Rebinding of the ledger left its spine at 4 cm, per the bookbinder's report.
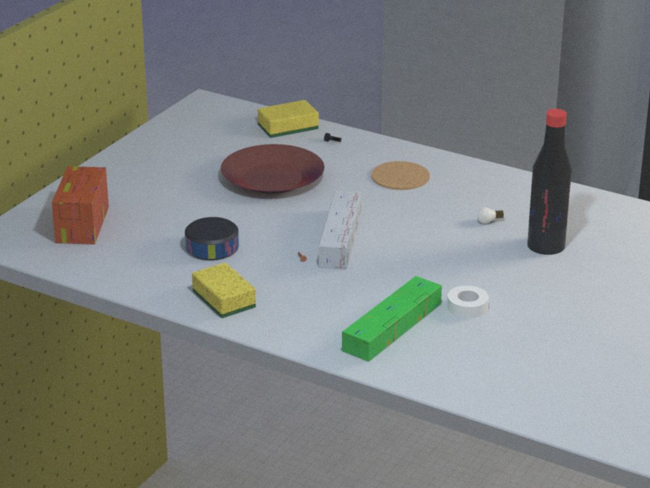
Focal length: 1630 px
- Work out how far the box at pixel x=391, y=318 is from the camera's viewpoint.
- 234 cm
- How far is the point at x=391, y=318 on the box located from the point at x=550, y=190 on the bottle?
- 36 cm
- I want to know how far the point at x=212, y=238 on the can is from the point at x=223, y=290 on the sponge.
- 15 cm
